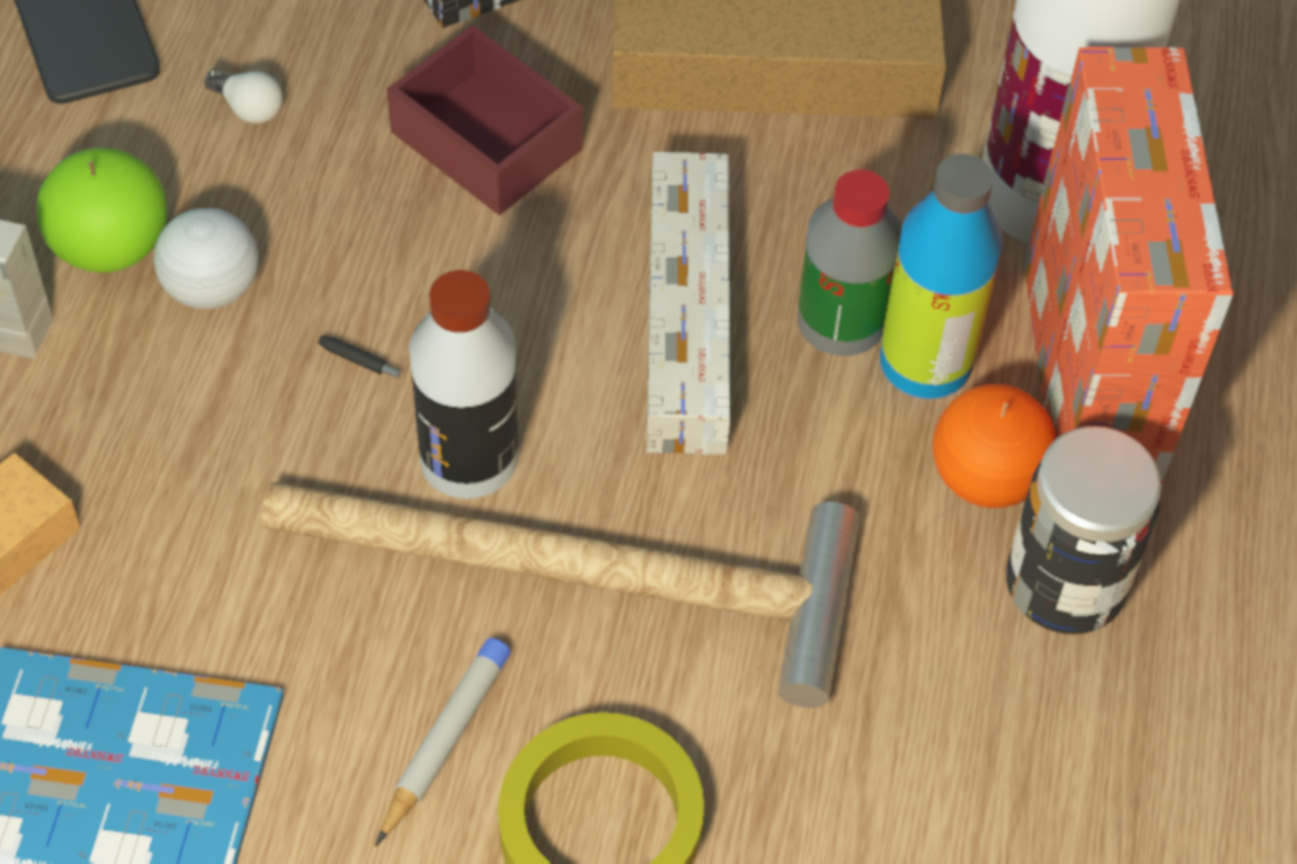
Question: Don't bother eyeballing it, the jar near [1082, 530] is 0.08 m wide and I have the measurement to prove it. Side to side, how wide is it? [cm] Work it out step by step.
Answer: True size = 8.0 cm, as given
So the width is 8.0 cm.
